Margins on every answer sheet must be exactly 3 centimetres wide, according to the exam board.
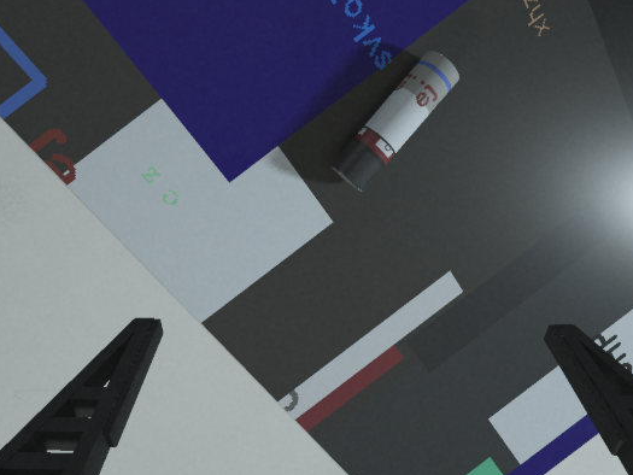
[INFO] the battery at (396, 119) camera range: 14.9 centimetres
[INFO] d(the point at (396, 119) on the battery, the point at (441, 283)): 7.4 centimetres
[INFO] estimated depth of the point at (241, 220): 16.1 centimetres
